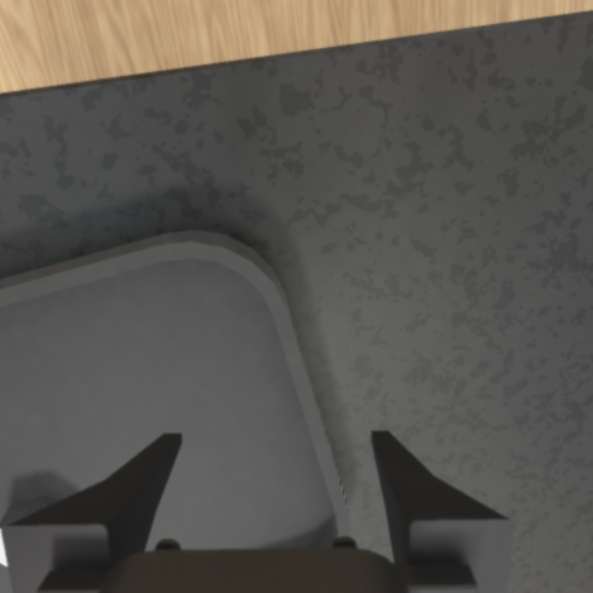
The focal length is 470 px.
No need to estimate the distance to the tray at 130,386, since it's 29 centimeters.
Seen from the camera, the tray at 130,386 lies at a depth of 29 centimeters.
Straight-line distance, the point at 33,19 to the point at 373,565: 124 centimeters.
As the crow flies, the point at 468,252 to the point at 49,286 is 23 centimeters.
